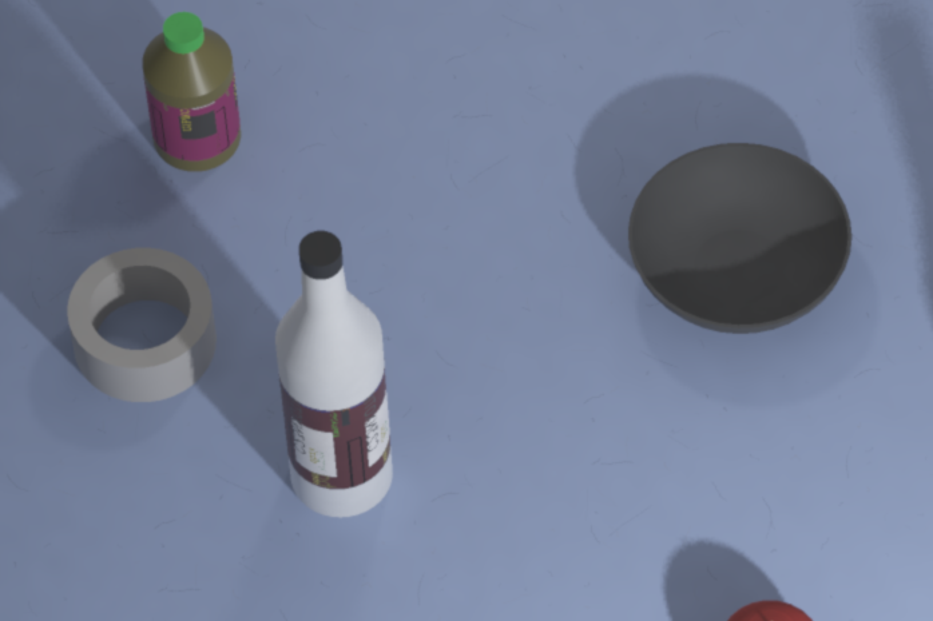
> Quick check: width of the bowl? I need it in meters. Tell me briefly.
I'd estimate 0.17 m.
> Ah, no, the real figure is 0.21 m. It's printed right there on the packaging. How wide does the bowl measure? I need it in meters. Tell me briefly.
According to the information above, 0.21 m.
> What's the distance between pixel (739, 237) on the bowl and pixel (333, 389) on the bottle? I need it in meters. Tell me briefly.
It comes to 0.53 m.
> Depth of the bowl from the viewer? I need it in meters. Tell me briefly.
It's 4.38 m away.
